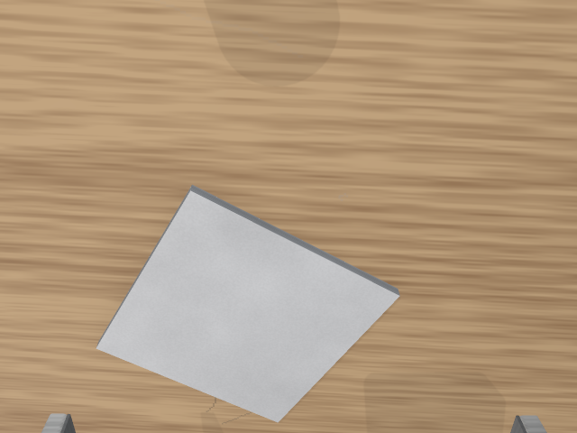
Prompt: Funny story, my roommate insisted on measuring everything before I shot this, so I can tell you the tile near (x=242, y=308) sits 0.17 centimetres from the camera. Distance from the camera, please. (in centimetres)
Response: Roughly 19.8 centimetres. The 0.17 centimetres figure must have the wrong number or unit.

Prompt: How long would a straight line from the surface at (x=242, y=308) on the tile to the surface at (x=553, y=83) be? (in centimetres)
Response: About 12 centimetres.

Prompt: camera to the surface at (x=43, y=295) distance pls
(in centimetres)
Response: About 19.9 centimetres.

